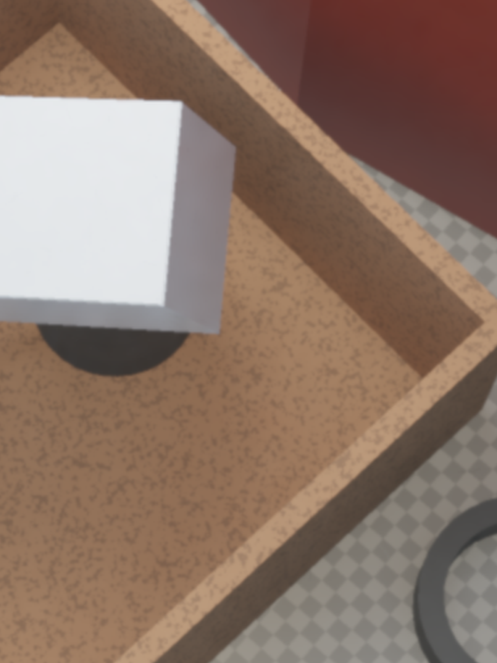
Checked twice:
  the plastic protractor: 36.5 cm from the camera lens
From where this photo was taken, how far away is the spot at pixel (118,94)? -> Estimated at 111.3 cm.
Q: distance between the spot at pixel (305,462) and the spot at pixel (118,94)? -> Just about 21.1 cm.
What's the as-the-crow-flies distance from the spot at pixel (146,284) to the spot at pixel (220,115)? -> The distance is about 19.2 cm.
